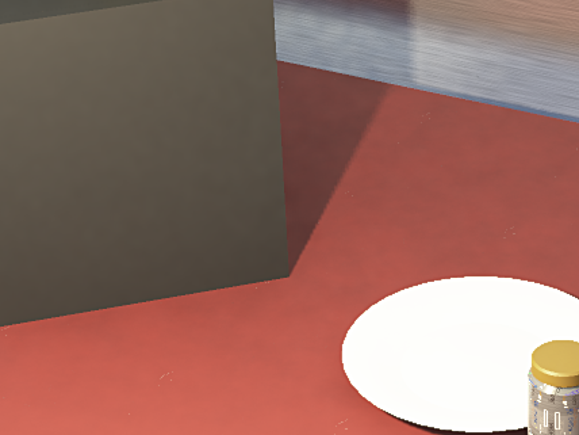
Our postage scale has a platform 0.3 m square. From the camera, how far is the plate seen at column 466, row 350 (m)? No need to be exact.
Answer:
2.3 m
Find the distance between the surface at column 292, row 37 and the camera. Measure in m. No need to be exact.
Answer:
3 m
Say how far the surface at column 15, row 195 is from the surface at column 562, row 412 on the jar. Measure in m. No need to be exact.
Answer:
0.6 m
